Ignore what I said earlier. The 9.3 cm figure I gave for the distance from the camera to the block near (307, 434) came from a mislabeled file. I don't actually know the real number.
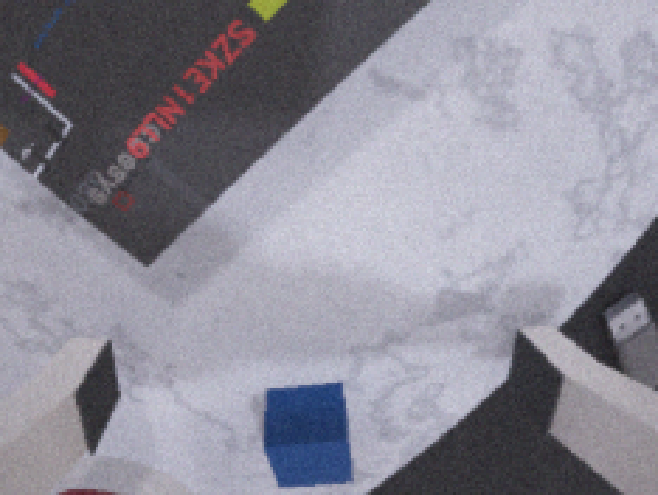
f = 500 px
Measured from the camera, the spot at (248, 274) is 11.7 cm away.
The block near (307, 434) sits 12.6 cm from the camera.
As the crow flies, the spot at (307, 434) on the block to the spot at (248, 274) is 4.6 cm.
